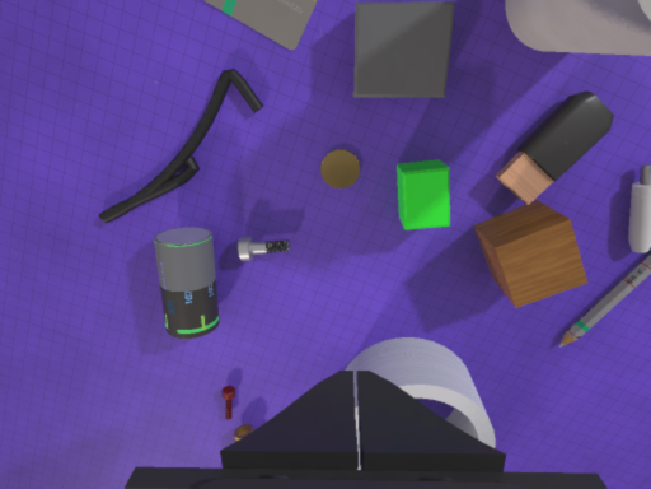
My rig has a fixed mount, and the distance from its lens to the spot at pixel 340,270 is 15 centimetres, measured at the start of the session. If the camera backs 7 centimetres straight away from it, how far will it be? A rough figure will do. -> 22 centimetres
